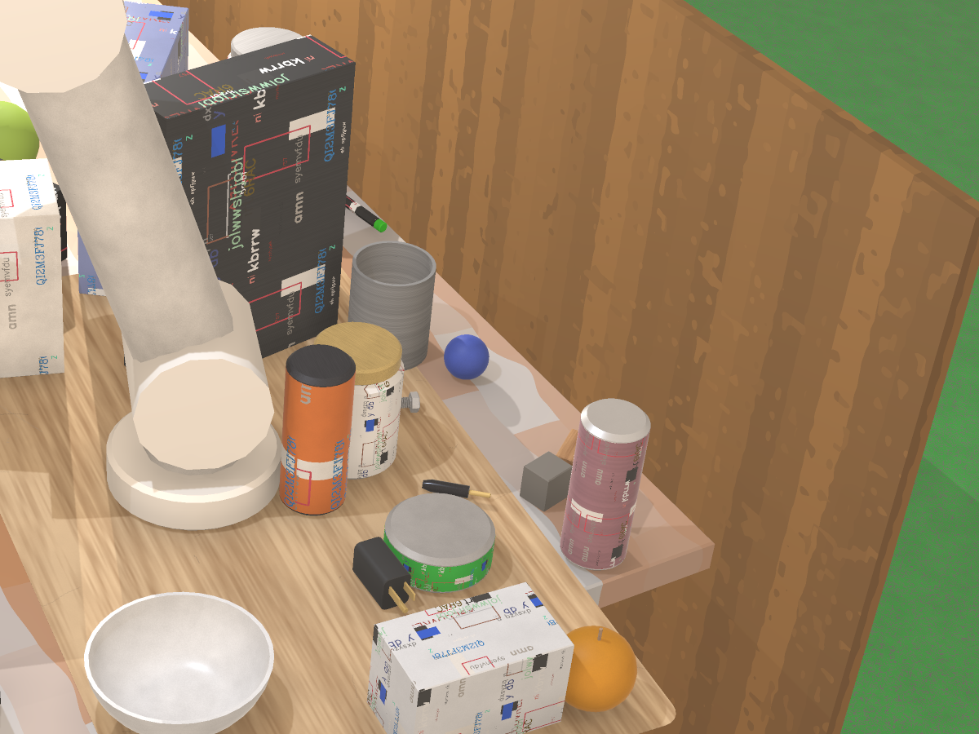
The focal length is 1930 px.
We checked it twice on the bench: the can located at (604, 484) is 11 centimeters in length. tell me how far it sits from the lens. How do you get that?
Real size ≈ 11.0 cm (as stated)
Edge pixels: (590, 570), (619, 400)
Size in pixels = sqrt((619 - 590)^2 + (570 - 400)^2) = 172 px
Depth = focal length * real size / size in pixels = 1930 * 11.0 / 172 = 123.4 cm
